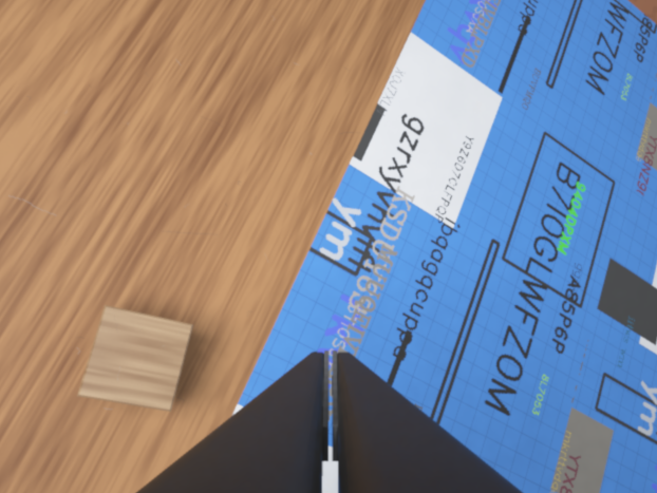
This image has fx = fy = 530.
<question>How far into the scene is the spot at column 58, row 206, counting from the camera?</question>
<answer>27 centimeters.</answer>
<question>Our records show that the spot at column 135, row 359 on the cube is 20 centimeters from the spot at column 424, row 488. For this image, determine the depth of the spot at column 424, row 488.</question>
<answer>That's 6 centimeters.</answer>
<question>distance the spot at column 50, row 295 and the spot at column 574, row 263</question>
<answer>Straight line: 35 centimeters.</answer>
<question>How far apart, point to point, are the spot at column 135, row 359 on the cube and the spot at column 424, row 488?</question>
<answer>Using the given value, 20 centimeters.</answer>
